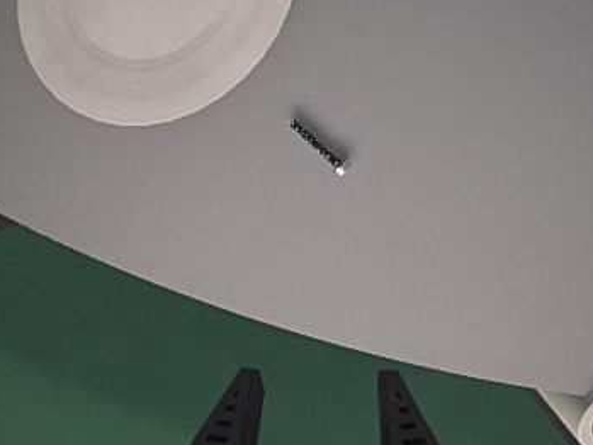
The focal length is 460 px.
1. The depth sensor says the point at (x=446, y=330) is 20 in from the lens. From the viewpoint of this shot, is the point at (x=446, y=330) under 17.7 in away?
No.
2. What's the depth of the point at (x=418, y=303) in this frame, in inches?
19.7 in.
